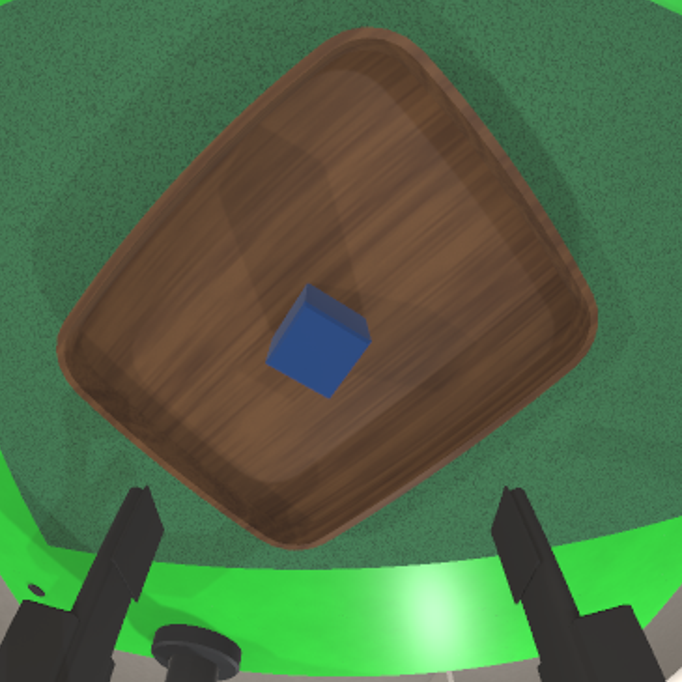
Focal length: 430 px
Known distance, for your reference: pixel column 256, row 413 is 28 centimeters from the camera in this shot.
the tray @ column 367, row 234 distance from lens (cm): 24
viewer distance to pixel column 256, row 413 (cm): 28
